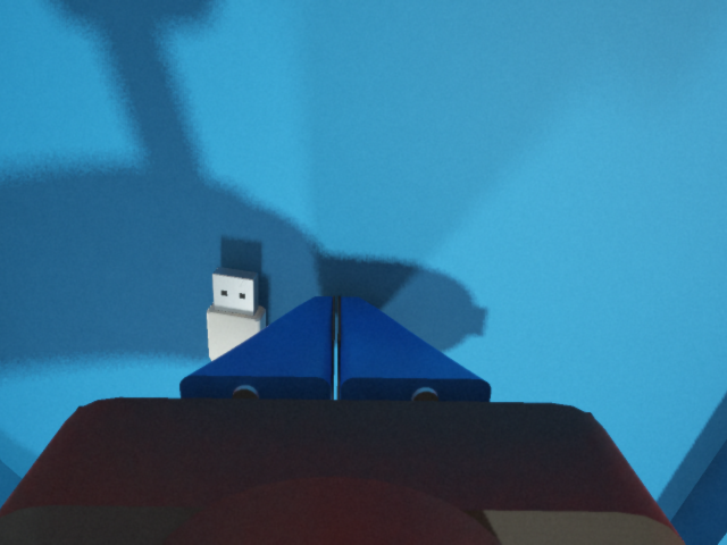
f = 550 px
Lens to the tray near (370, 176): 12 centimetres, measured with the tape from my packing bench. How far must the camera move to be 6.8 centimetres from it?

5.2 centimetres

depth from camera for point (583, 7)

10 centimetres

